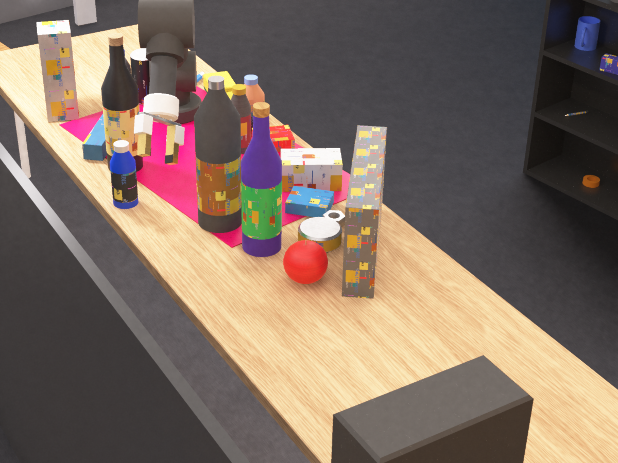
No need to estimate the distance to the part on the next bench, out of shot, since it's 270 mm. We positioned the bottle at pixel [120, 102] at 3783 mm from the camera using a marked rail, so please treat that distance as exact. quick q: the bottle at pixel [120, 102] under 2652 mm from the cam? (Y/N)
N.
